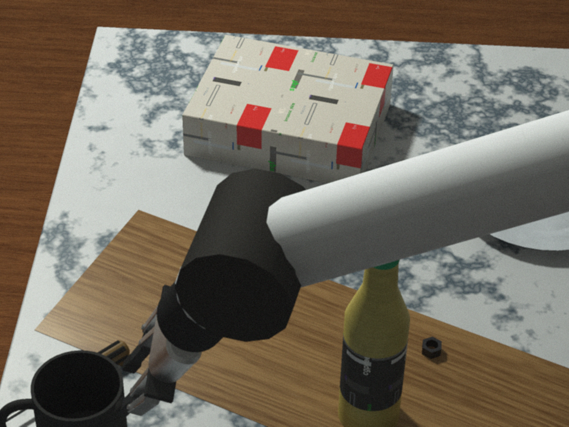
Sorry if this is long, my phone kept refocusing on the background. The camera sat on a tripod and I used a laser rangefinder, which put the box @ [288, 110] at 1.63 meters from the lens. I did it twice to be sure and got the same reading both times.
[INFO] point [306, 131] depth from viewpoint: 1.602 meters
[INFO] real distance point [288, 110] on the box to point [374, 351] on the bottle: 0.439 meters
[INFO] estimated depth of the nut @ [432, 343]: 1.443 meters
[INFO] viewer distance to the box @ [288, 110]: 1.63 meters
